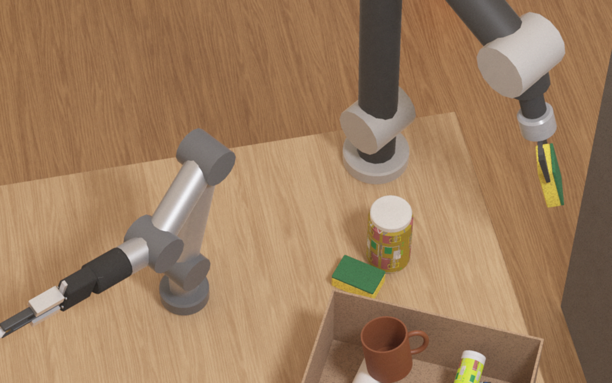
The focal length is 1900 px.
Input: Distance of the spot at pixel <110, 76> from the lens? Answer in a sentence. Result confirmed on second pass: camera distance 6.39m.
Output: That's 6.39m.
